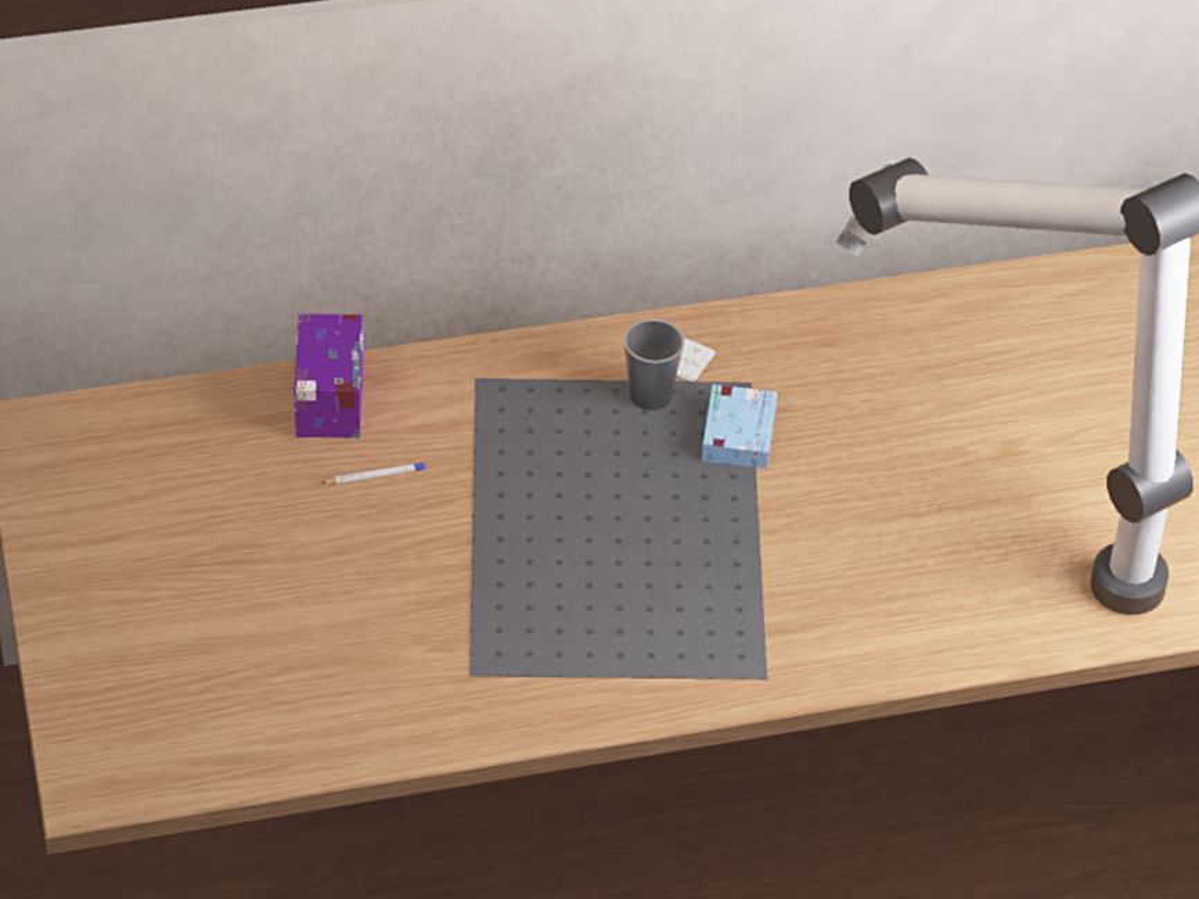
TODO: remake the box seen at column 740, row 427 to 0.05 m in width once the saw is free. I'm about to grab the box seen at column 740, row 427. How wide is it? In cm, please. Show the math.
Distance ≈ 383.6 cm
Edge pixels: (707, 422), (771, 430)
Span in pixels = √((771 − 707)² + (430 − 422)²) = 64 px
Focal length ≈ 3580 px
True span = distance × span in pixels ÷ focal length = 383.6 × 64 ÷ 3580 = 6.9 cm
